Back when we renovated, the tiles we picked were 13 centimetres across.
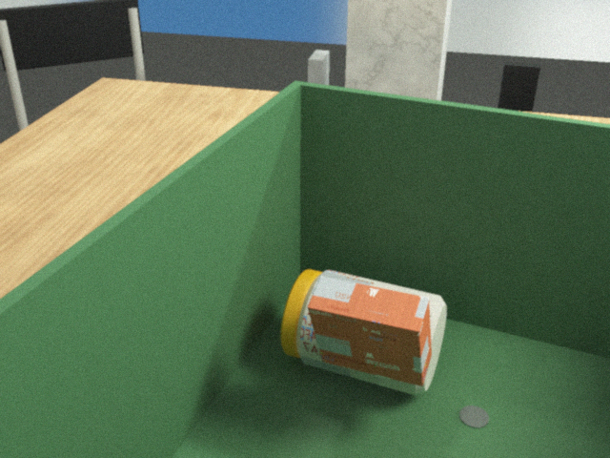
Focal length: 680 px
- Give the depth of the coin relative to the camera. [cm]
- Looks like 55.6 centimetres.
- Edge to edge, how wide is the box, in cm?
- Somewhere near 8.8 centimetres.
